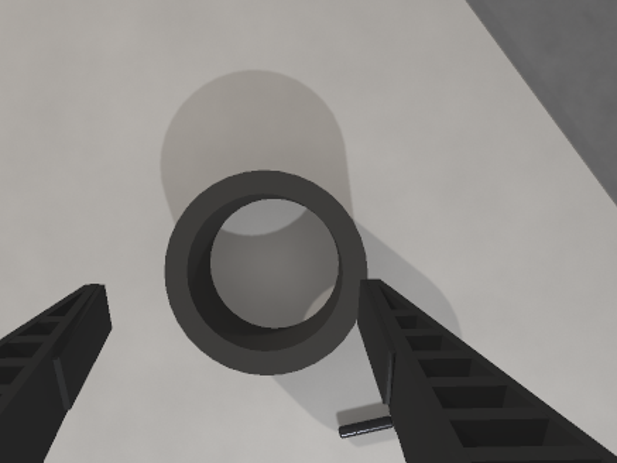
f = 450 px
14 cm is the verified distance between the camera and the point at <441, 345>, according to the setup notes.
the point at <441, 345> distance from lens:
14 cm
